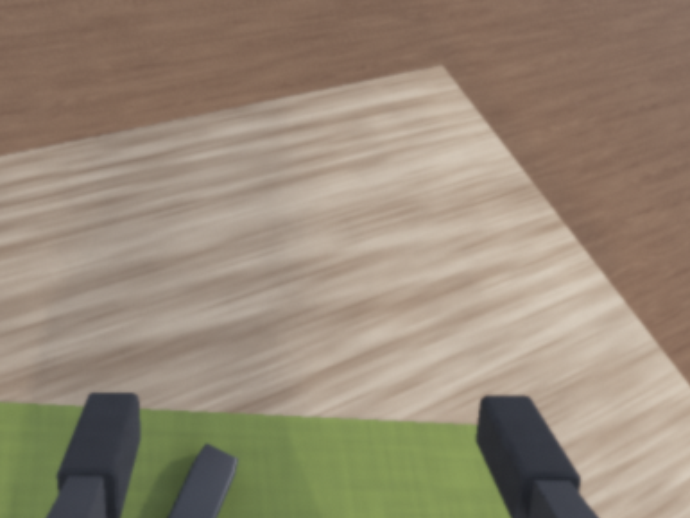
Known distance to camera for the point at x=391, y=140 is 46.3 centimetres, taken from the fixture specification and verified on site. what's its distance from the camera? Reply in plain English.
It's 46.3 centimetres.
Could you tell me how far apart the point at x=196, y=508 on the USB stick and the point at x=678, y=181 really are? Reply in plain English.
Straight line: 156.5 centimetres.
